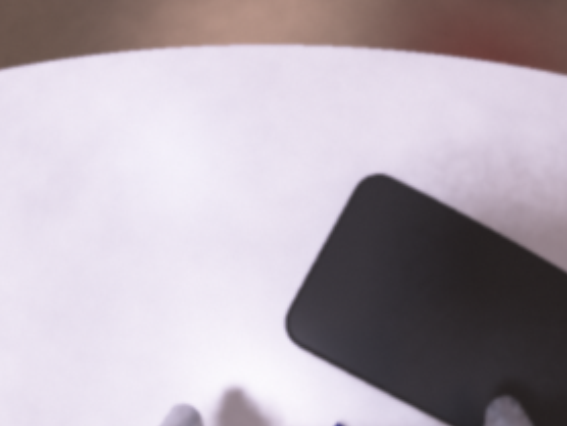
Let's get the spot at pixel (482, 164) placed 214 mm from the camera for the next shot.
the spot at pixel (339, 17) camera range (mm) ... 1305
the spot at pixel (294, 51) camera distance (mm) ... 221
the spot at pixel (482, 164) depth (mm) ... 195
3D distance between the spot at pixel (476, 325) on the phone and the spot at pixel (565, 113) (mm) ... 107
